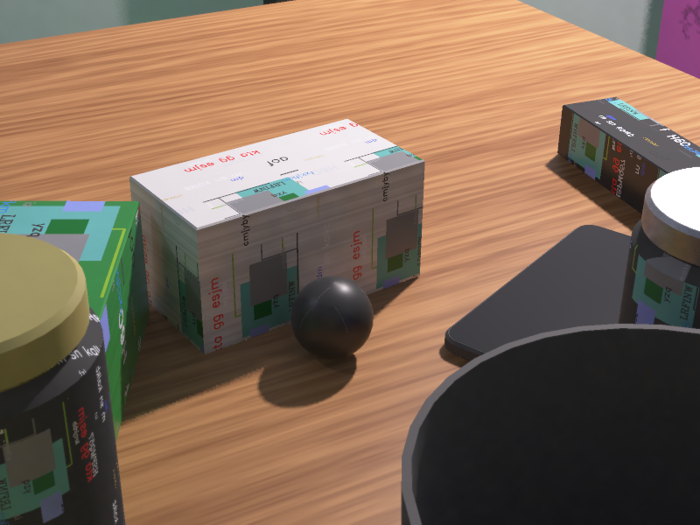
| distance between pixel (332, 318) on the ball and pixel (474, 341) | 7 cm. |
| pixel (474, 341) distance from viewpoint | 55 cm. |
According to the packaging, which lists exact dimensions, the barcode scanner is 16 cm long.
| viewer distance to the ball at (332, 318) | 52 cm. |
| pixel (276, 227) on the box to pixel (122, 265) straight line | 8 cm. |
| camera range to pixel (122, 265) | 50 cm. |
